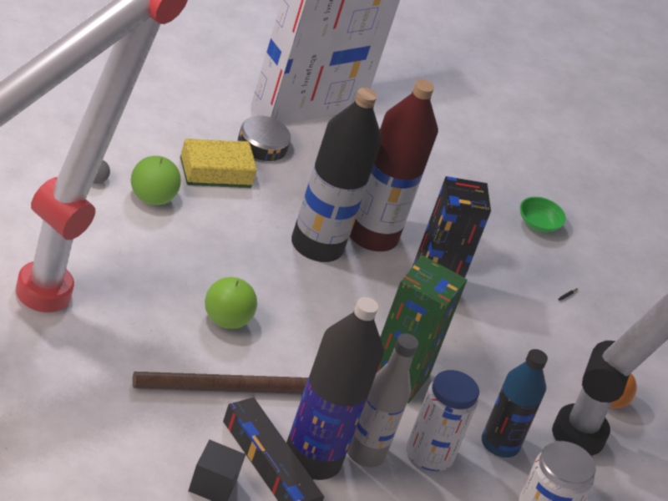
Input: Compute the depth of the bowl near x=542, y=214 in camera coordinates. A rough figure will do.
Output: 405 centimetres
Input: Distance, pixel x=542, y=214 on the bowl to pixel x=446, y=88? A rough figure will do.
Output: 34 centimetres
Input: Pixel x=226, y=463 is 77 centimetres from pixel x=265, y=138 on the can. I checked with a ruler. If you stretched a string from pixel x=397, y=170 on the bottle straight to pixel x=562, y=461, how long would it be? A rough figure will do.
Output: 57 centimetres
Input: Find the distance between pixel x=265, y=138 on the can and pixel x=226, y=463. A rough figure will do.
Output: 77 centimetres
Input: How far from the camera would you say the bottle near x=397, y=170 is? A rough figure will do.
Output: 379 centimetres
